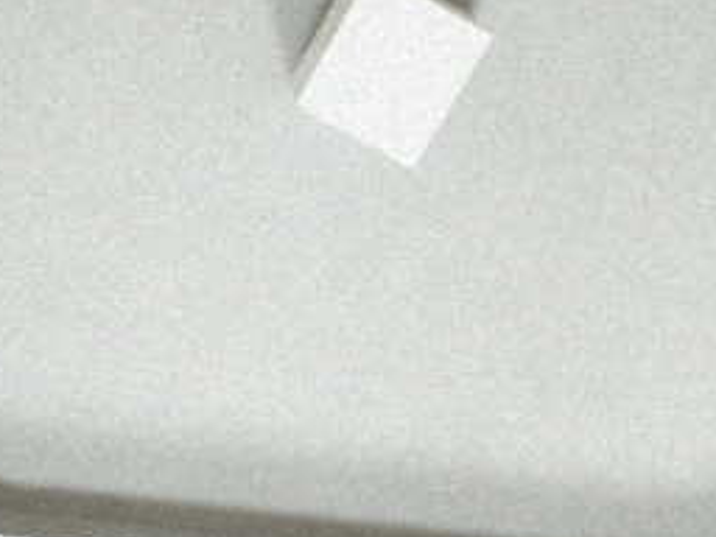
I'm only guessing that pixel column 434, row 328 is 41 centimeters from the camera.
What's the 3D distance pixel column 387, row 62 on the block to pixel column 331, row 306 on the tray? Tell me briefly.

Roughly 5.4 centimeters.

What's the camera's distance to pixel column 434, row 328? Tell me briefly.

Somewhere near 30.6 centimeters.

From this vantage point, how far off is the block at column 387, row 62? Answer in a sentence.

Its depth is about 26.9 centimeters.

